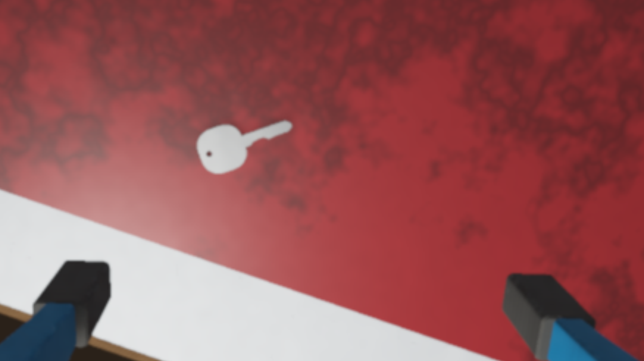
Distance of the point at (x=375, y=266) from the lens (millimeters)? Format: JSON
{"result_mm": 423}
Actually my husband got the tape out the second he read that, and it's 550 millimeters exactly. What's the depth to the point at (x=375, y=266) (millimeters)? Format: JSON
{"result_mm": 550}
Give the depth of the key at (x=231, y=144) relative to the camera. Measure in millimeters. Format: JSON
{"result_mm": 508}
